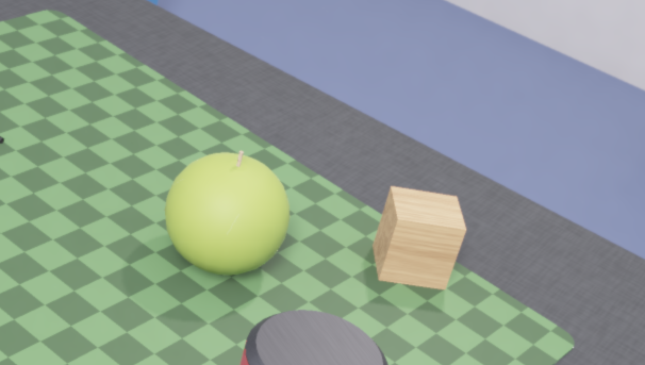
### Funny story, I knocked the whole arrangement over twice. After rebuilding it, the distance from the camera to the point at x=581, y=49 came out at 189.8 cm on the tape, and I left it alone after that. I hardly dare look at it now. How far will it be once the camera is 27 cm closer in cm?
162.8 cm

